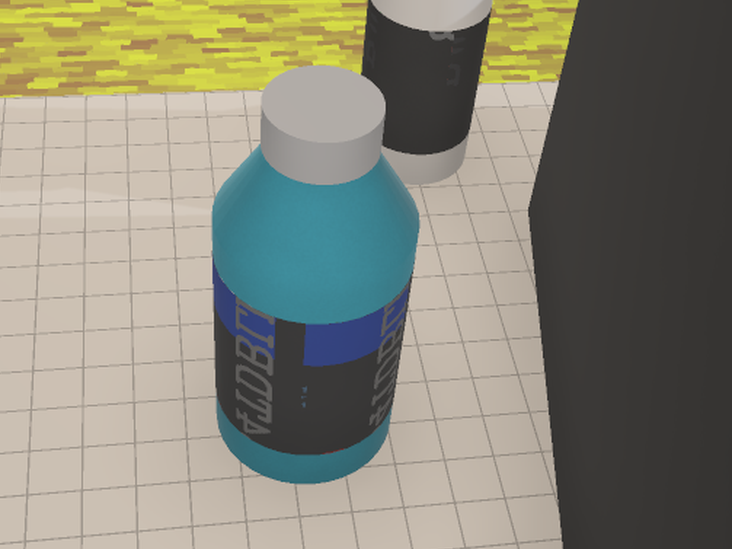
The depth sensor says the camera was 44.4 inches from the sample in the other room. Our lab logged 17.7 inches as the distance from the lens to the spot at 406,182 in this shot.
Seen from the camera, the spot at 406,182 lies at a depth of 17.7 inches.
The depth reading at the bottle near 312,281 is 11.5 inches.
